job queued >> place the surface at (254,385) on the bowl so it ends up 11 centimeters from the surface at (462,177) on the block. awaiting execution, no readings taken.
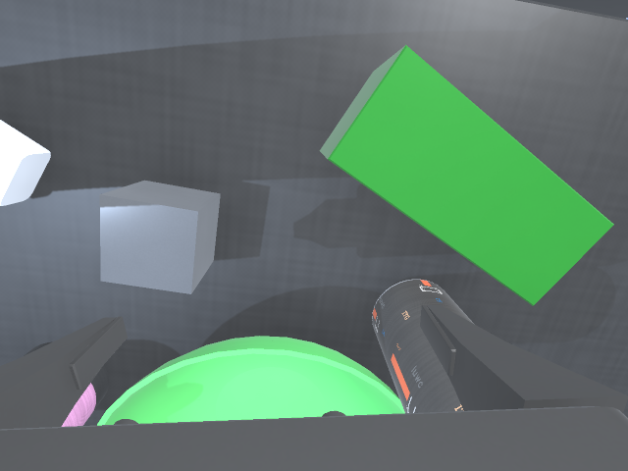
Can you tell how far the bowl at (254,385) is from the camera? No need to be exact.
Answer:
22 centimeters.
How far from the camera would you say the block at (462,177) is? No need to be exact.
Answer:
13 centimeters.
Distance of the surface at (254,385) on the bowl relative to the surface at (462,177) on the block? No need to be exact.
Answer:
19 centimeters.
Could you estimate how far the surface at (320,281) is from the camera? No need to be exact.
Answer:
21 centimeters.
